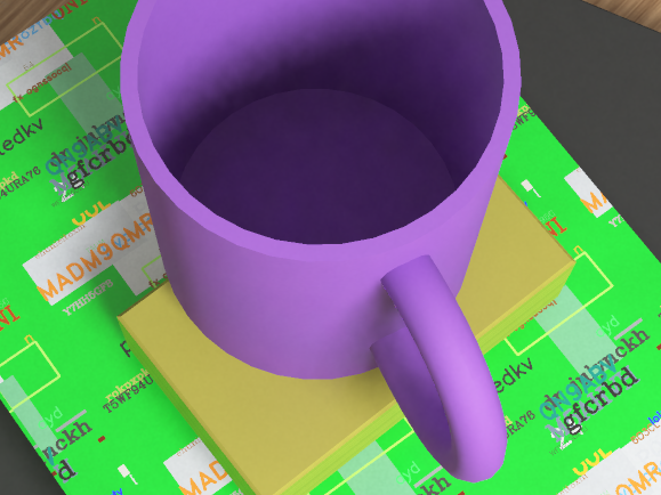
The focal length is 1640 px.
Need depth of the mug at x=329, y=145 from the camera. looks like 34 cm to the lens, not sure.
36.7 cm

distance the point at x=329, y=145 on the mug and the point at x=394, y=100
1.8 cm

